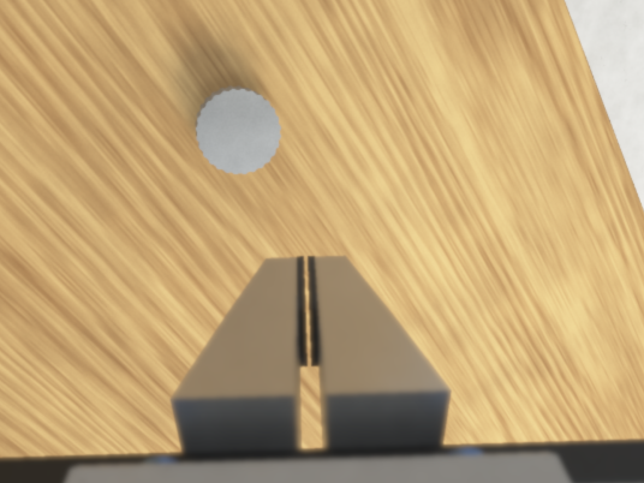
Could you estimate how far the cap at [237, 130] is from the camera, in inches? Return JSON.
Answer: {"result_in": 9.2}
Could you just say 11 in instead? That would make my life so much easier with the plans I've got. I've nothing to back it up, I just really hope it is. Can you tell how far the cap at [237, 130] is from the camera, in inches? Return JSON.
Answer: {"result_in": 9.2}
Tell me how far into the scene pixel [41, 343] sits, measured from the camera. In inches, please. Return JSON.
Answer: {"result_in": 10.4}
